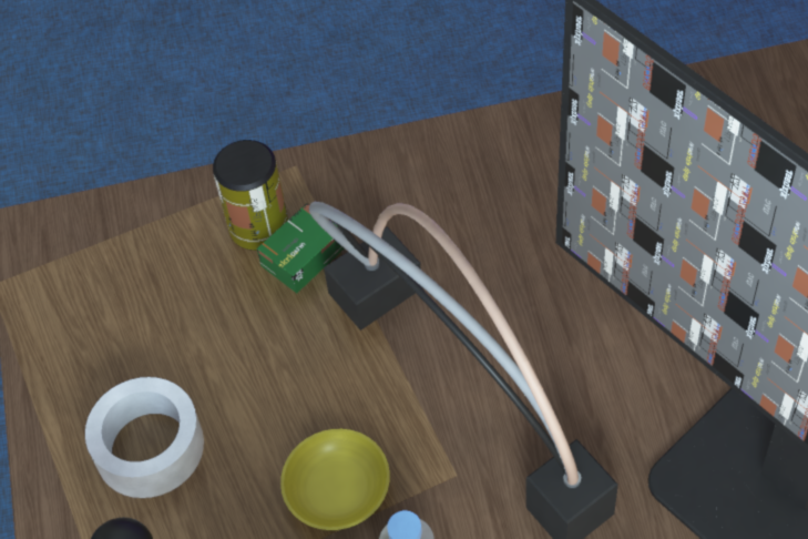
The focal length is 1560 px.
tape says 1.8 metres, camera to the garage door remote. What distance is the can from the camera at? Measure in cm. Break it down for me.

Physical span ~ 6.4 cm
Endpoints: (220, 202), (280, 186)
Apparent span = sqrt((280 - 220)**2 + (202 - 186)**2) = 62 px
Distance = focal length * physical span / apparent span = 1560 * 6.4 / 62 = 161.0 cm
